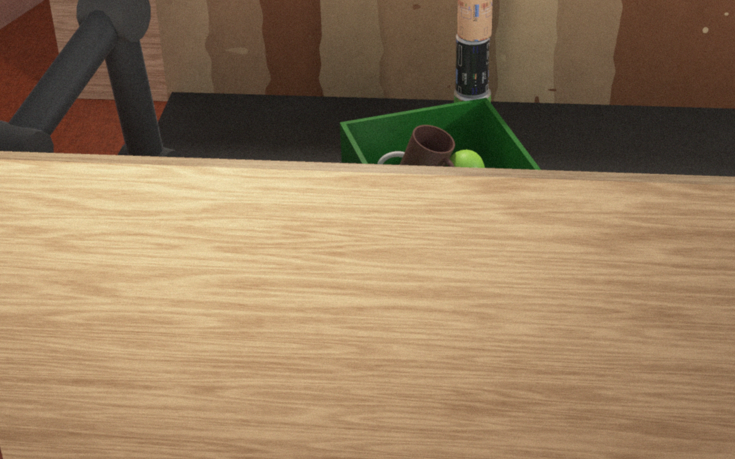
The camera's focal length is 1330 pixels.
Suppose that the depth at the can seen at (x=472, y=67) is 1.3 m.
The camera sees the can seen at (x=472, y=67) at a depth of 1.3 m.
